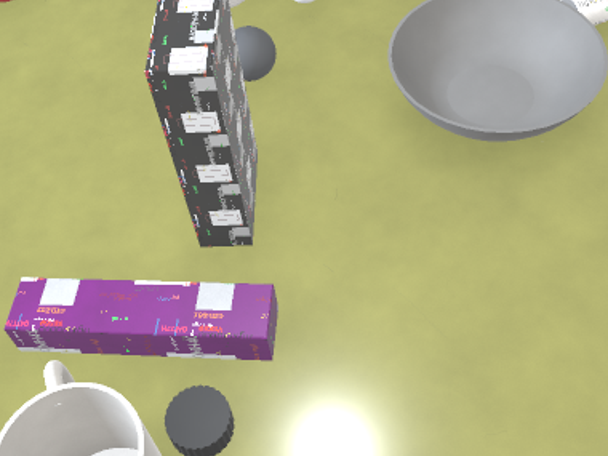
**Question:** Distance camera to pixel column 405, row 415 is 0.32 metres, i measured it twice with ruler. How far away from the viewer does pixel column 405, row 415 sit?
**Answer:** 0.32 metres

